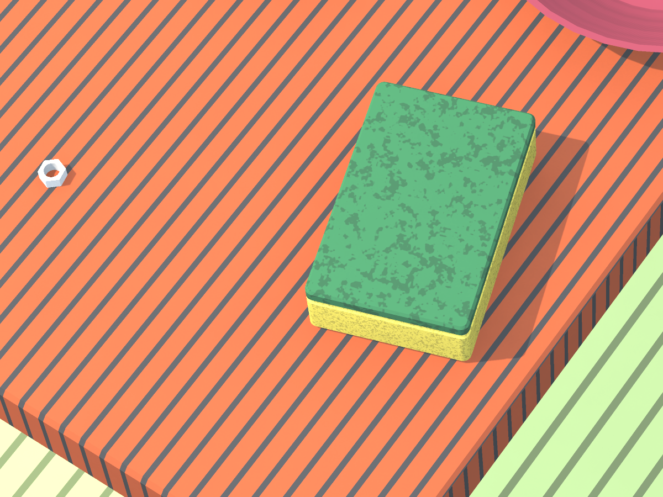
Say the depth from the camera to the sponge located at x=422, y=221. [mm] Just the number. 1137
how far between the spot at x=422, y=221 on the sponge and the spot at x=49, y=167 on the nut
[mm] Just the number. 156
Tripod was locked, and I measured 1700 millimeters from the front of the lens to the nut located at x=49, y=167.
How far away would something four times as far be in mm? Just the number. 6800
